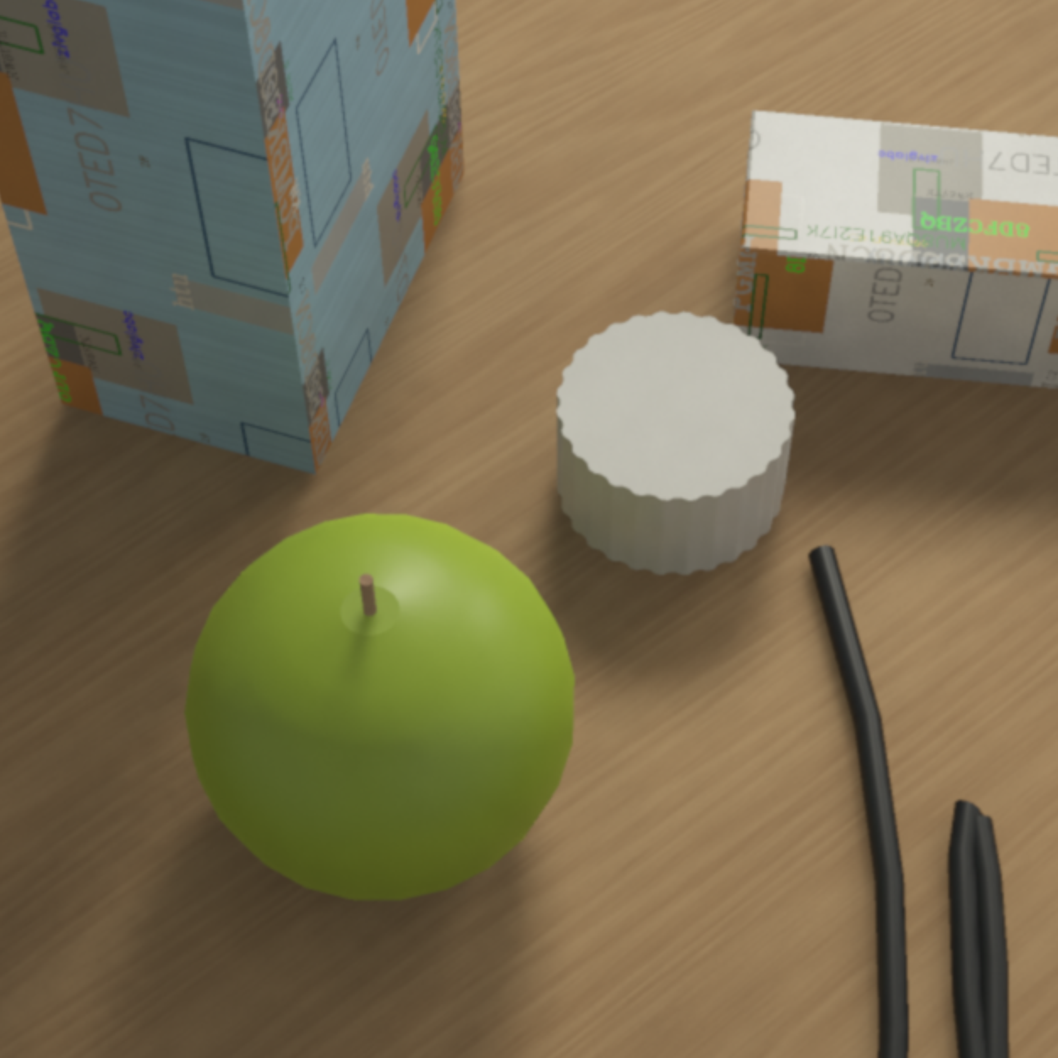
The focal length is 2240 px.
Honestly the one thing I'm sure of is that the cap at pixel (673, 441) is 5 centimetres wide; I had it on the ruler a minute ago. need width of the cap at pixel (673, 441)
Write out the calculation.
Actual size ~ 5.0 cm (from the question)
Answer: 5.0 cm
